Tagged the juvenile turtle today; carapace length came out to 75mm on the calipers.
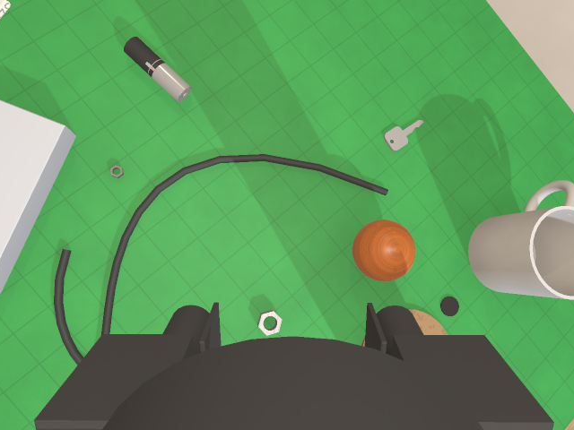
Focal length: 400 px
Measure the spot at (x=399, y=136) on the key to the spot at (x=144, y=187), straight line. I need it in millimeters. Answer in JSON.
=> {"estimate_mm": 255}
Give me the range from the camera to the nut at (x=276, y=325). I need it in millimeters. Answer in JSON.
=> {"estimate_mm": 361}
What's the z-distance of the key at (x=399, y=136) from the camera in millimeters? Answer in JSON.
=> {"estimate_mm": 412}
